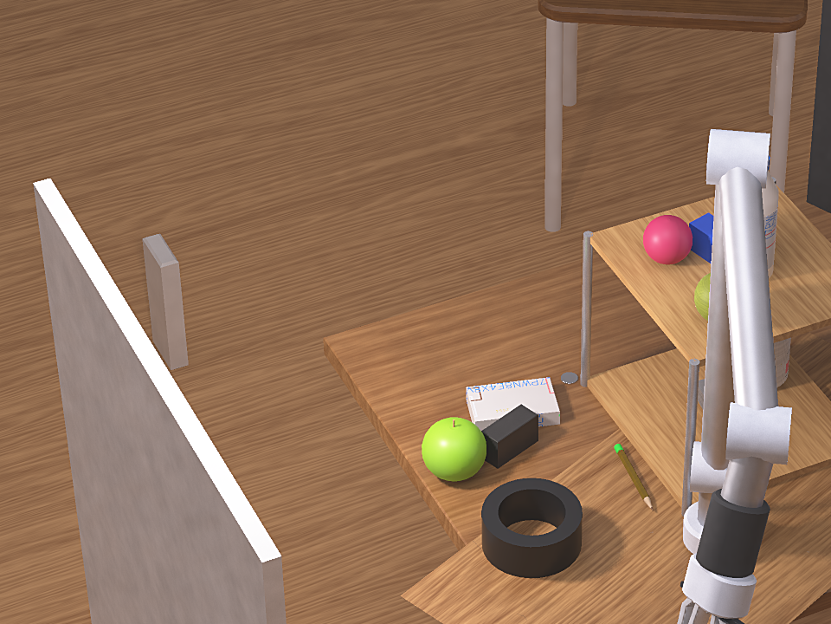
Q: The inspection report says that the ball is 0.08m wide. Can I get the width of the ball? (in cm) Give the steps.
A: Real size: about 8.0 cm, as given
No estimate is needed, so the answer is 8.0 cm.
